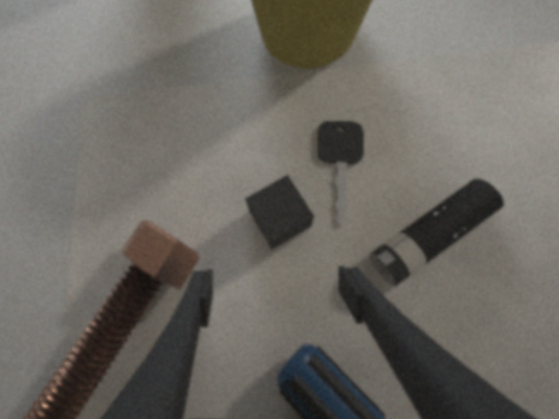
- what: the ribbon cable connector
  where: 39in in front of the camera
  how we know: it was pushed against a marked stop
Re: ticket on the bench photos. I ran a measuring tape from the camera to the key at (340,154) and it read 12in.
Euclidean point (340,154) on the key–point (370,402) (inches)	6.3
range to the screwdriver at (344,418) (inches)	9.3
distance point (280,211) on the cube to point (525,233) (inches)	6.6
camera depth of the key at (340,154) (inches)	12
